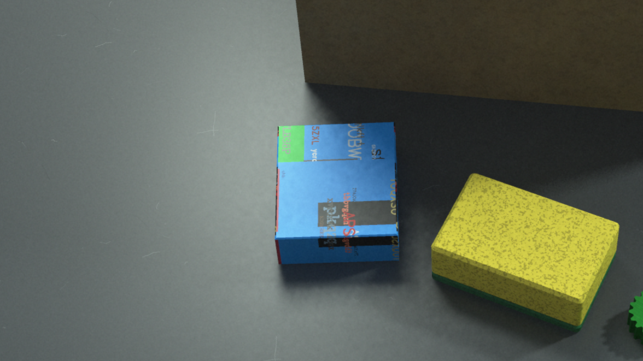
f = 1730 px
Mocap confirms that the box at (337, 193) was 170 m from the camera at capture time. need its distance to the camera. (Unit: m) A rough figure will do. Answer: I think there's been a mix-up: it looks like 1.03 m, not 170 m.
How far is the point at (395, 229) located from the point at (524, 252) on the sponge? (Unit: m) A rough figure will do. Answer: 0.08 m.
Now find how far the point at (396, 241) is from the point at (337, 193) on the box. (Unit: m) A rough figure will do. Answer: 0.05 m.
